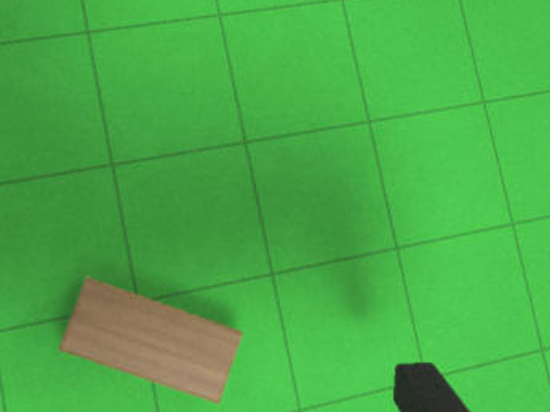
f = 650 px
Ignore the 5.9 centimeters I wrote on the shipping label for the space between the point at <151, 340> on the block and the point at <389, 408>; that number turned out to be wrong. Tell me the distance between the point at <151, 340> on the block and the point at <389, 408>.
around 7.3 centimeters

